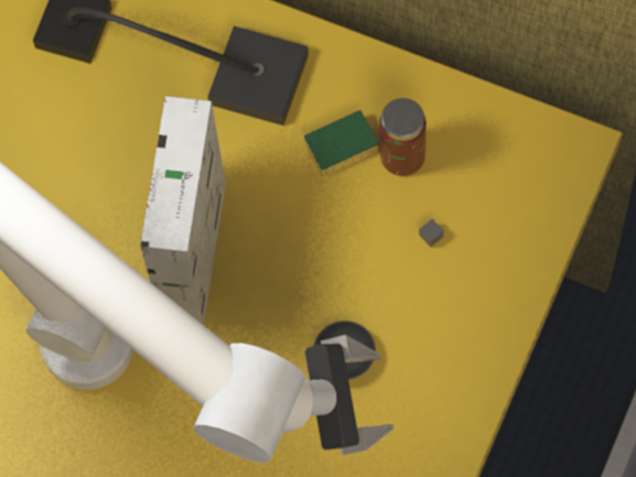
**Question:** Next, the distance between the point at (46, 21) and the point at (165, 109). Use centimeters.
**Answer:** 39 cm

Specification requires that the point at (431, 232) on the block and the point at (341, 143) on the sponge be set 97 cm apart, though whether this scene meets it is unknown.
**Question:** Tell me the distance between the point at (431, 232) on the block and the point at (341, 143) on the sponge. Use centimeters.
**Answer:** 18 cm

